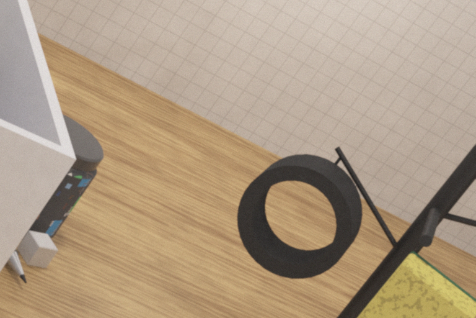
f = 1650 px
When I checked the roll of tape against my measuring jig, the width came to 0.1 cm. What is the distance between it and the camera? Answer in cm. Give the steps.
0.1 cm can't be right, so I'll go by the picture.
True size ≈ 10.2 cm
Edges: (254, 179), (344, 252)
Size in the image = √((344 - 254)² + (252 - 179)²) = 116 px
Distance from the camera = focal length × true size / size in the image = 1650 × 10.2 / 116 = 145.1 cm
